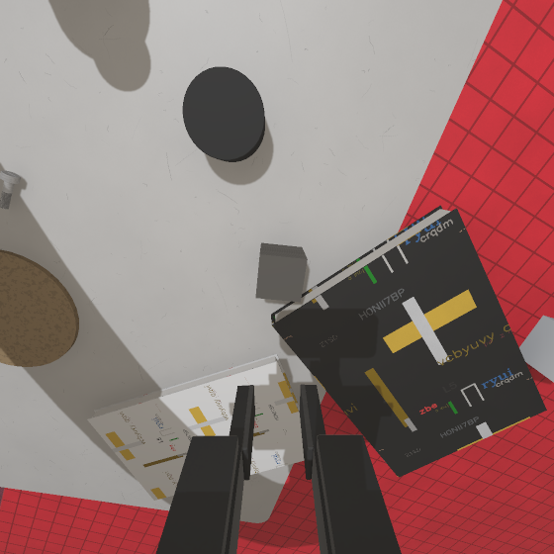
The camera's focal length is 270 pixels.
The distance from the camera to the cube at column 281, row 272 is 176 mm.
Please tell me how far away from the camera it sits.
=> No need to estimate: it's 176 mm.
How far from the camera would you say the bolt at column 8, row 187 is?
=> 176 mm from the camera.
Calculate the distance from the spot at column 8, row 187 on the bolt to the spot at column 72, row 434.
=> 233 mm
